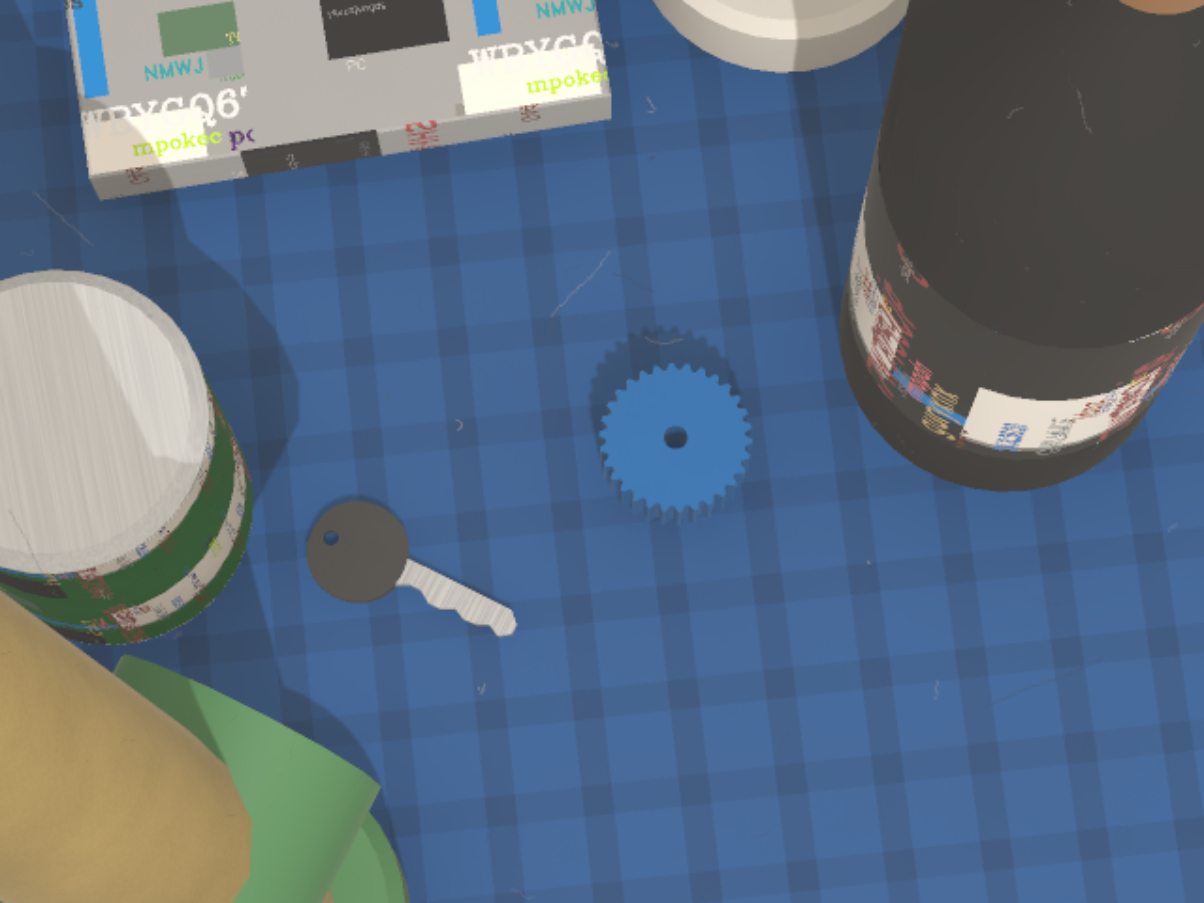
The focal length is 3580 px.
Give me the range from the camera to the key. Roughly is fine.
Approx. 95 cm
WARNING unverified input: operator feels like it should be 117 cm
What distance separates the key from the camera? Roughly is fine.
Approx. 95 cm
